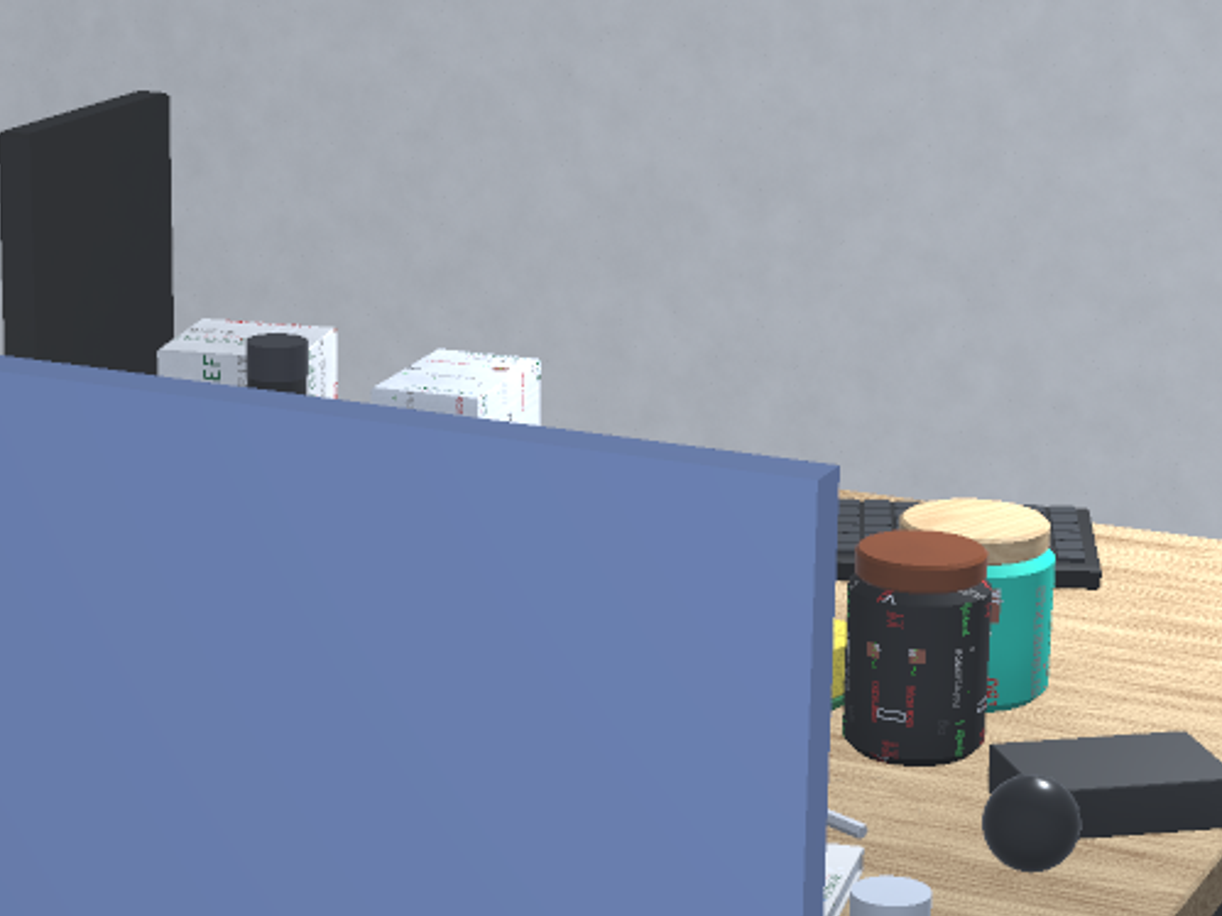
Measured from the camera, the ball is 5.8 feet away.
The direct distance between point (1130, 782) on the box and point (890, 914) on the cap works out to 0.7 feet.
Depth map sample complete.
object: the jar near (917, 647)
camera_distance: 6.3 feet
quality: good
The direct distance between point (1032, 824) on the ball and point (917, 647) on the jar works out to 0.5 feet.
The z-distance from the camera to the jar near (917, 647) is 6.3 feet.
